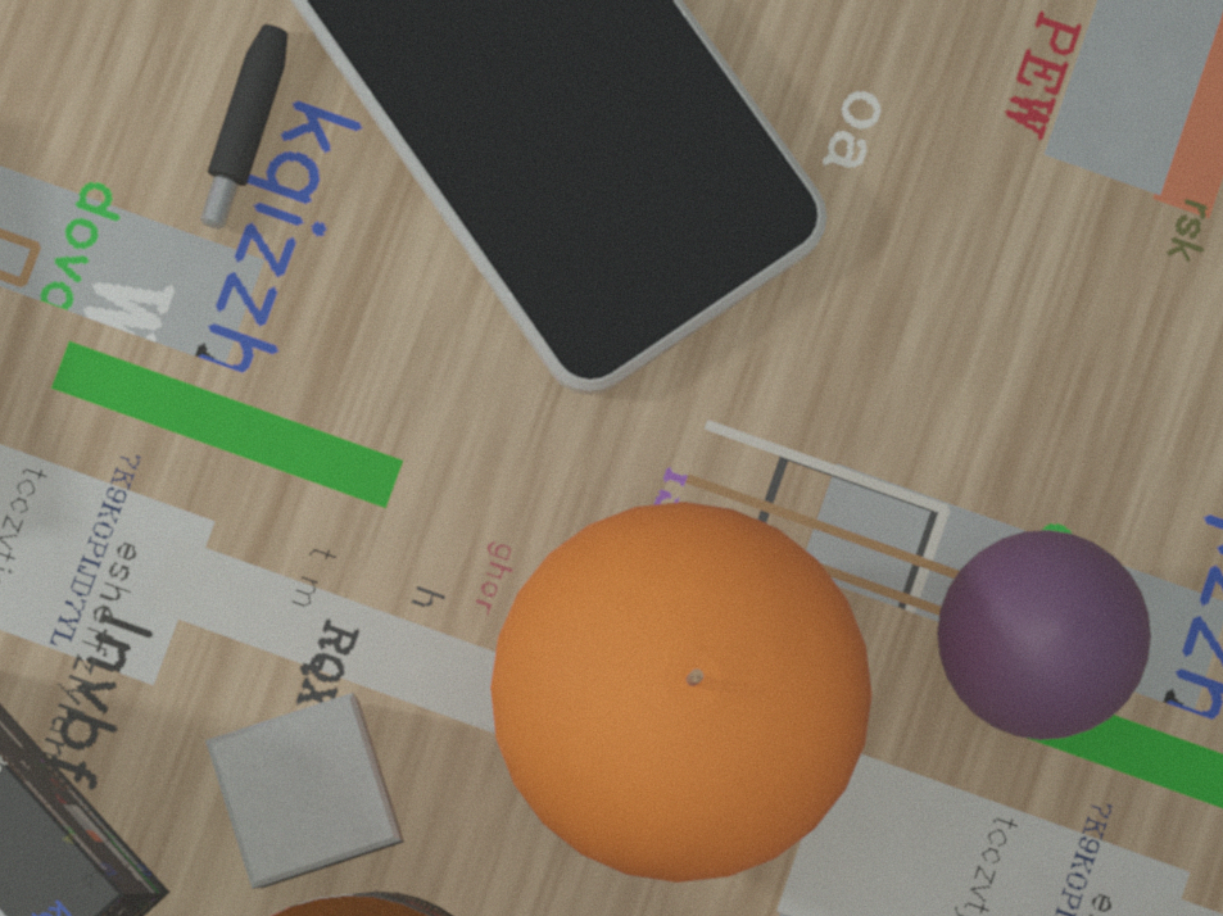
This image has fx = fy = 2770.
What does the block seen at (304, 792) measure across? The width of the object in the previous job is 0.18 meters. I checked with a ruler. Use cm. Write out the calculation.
Depth ≈ 55.3 cm
Opposite edges: (228, 815), (380, 767)
Size in the image = √((380 − 228)² + (815 − 767)²) = 159 px
Actual size = depth × size in the image / focal length = 55.3 × 159 / 2770 = 3.2 cm
